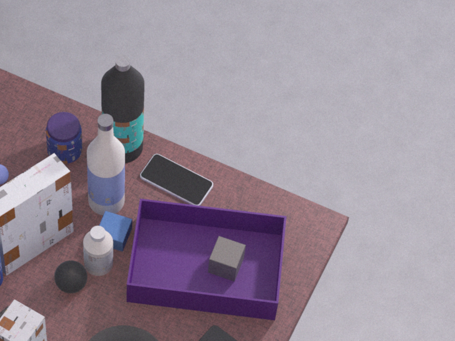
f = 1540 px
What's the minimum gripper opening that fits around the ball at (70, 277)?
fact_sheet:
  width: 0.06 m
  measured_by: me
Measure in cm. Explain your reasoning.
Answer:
Real size: about 6.0 cm, as given
There's nothing to calculate: the width is 6.0 cm.
